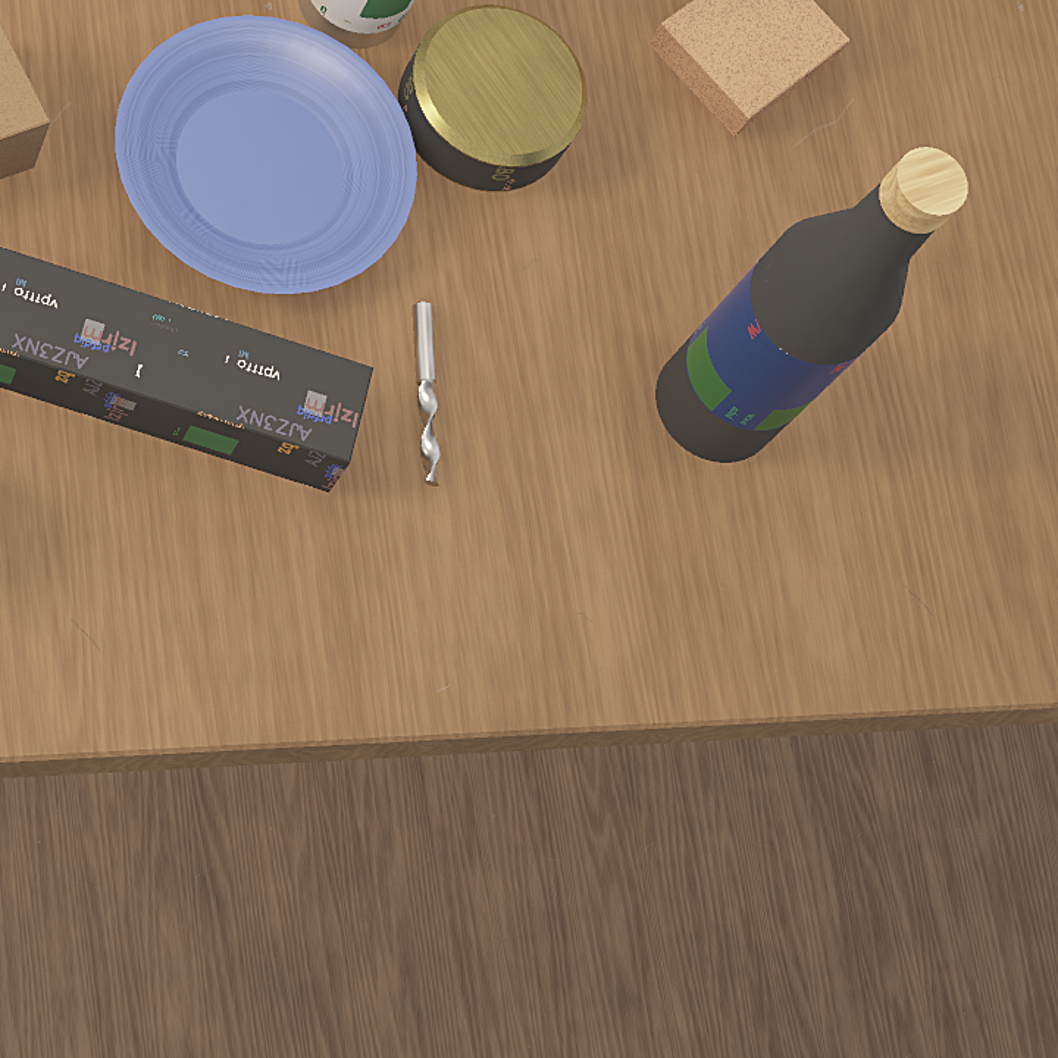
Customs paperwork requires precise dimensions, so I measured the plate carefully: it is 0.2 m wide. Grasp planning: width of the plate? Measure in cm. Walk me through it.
Real size ≈ 20.0 cm (from the question)
So the width is 20.0 cm.
